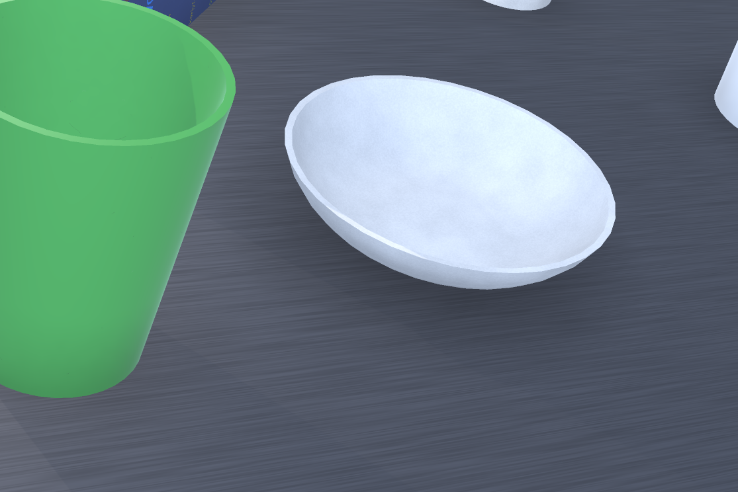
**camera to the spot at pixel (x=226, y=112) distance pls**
0.463 m

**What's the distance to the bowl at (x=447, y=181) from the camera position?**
0.67 m

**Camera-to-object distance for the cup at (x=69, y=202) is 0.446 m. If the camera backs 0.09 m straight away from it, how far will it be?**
0.536 m

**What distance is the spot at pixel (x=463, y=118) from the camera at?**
0.682 m

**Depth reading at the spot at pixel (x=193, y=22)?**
0.741 m

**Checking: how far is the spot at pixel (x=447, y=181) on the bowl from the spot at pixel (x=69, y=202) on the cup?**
0.257 m

